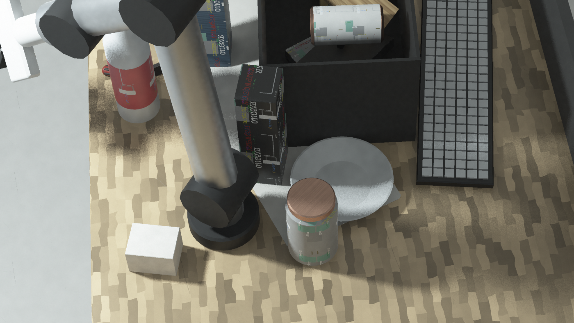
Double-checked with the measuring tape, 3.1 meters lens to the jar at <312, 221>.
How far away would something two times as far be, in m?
6.2 meters

